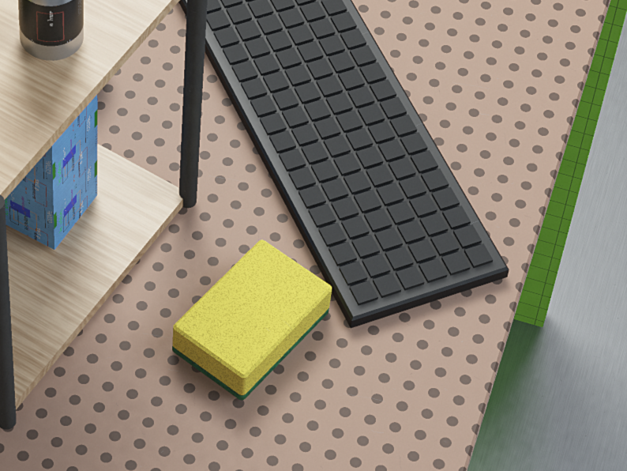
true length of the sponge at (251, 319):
0.11 metres.
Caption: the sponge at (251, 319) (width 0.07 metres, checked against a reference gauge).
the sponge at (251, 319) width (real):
0.07 metres.
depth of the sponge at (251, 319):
1.67 metres.
